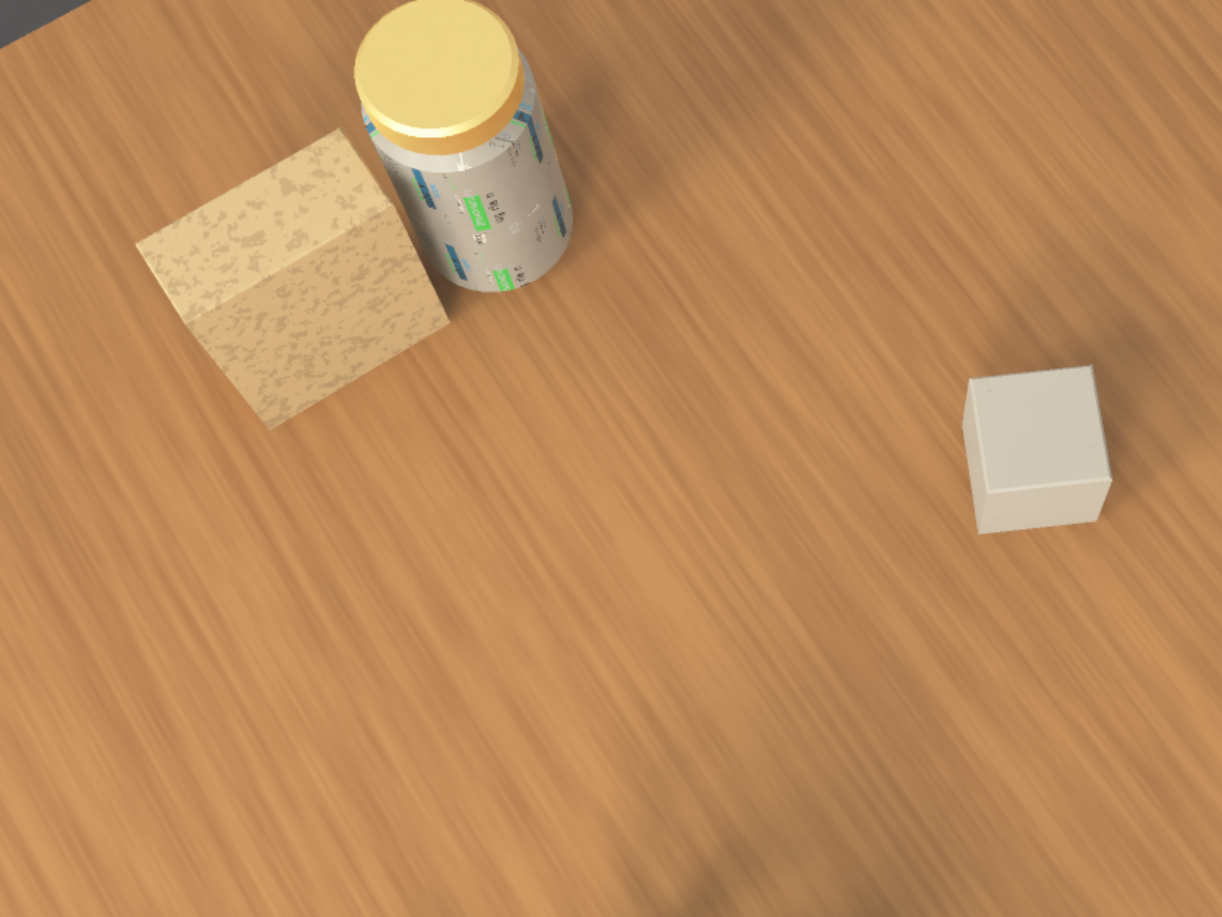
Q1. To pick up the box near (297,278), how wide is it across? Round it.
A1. roughly 3 inches

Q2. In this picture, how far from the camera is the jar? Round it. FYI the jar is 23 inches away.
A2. 23 inches

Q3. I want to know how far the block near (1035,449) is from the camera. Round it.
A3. roughly 24 inches

